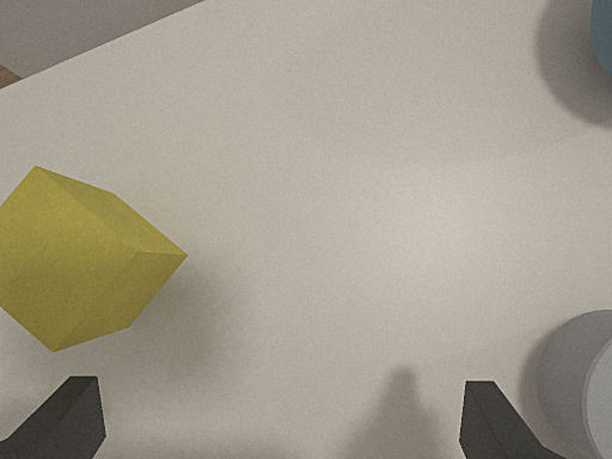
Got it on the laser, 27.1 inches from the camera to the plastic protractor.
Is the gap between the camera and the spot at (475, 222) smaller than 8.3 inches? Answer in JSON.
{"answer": true}
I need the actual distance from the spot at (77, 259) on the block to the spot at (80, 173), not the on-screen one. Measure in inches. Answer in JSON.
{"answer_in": 2.7}
